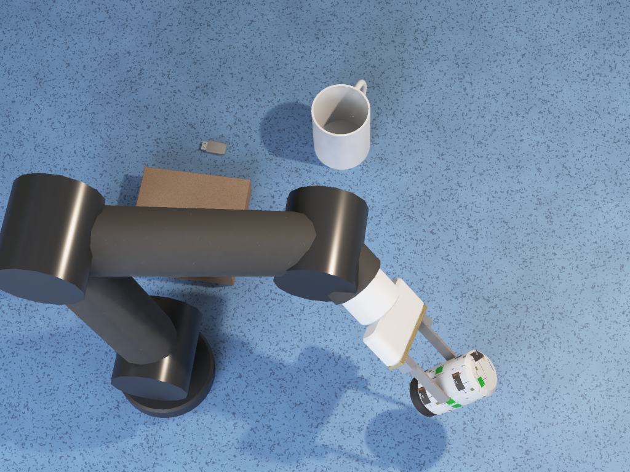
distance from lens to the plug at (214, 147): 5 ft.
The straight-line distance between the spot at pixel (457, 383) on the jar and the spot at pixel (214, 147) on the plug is 1.4 ft.
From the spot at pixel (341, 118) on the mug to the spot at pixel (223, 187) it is 0.5 ft.
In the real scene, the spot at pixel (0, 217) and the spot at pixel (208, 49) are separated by 1 ft, point to point.
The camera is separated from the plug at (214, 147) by 5 ft.
